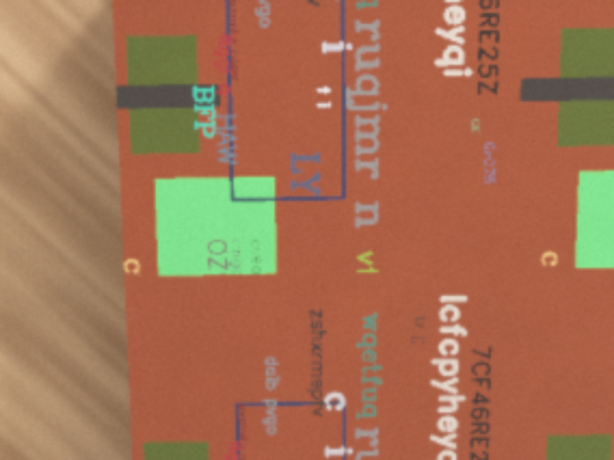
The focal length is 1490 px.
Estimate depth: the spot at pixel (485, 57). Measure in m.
0.212 metres
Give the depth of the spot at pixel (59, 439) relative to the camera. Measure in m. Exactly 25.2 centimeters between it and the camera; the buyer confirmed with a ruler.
0.252 metres
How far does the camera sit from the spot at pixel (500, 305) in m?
0.227 metres
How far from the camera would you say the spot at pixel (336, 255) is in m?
0.225 metres
